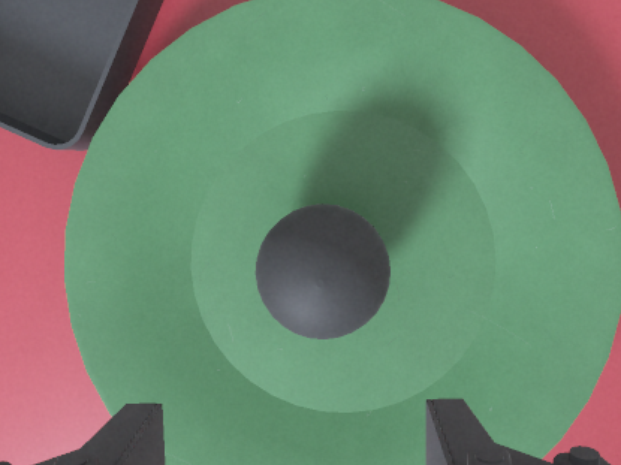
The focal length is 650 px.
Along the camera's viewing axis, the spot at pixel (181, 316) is 0.307 m out.
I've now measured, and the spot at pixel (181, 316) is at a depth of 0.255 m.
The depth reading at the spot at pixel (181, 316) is 0.255 m.
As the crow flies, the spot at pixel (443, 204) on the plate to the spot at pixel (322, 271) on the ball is 0.067 m.
